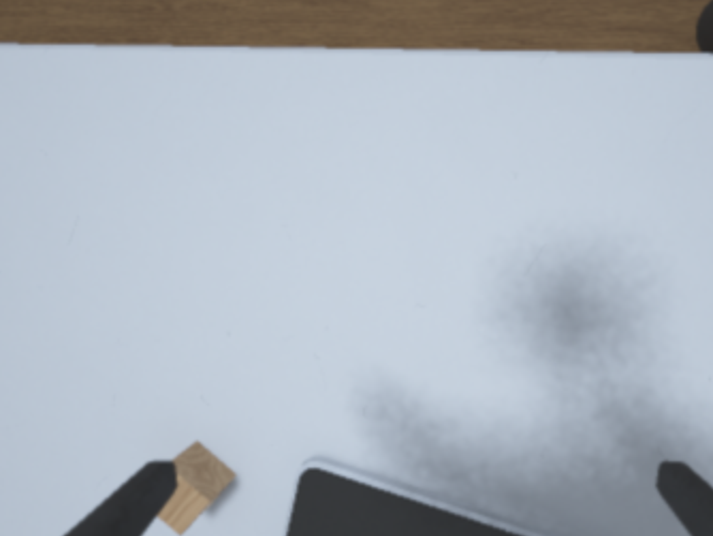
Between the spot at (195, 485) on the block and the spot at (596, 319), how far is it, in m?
Close to 0.177 m.
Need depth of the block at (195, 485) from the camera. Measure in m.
About 0.233 m from the camera.
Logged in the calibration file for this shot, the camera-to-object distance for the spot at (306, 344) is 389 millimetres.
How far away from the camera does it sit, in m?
Using the given value, 0.389 m.
